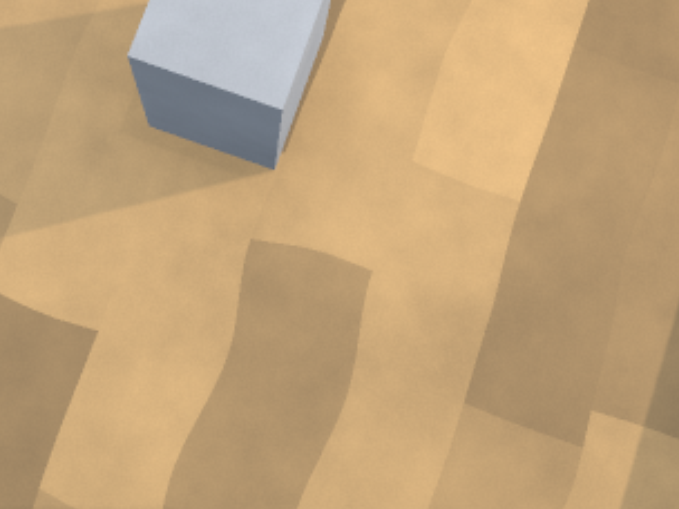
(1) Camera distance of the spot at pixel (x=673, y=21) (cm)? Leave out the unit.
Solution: 43
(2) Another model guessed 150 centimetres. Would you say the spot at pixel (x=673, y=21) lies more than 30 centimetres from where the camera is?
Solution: Yes
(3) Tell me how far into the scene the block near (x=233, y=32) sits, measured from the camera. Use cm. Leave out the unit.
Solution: 33
